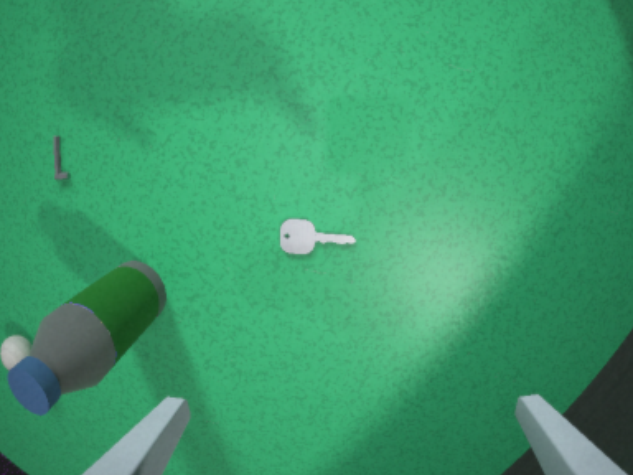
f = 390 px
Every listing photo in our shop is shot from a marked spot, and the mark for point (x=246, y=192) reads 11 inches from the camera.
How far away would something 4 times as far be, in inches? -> 44
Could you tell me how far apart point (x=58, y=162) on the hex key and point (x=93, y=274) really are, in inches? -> 4
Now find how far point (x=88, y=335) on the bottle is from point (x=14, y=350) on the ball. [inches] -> 7.9
